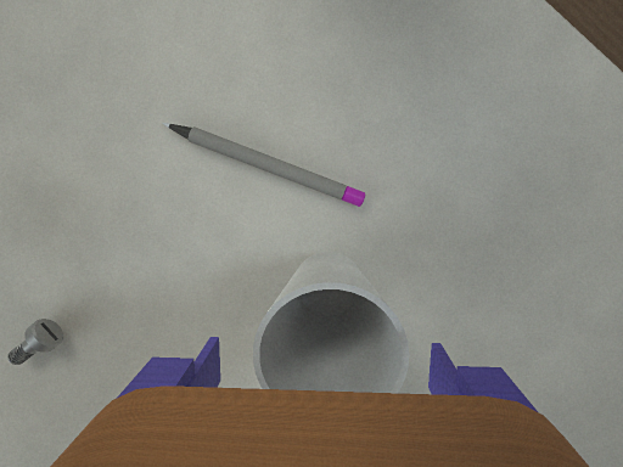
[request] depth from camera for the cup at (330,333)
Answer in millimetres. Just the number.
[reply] 250
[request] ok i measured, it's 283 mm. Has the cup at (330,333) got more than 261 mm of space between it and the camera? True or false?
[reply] True
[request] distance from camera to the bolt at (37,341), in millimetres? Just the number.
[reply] 298
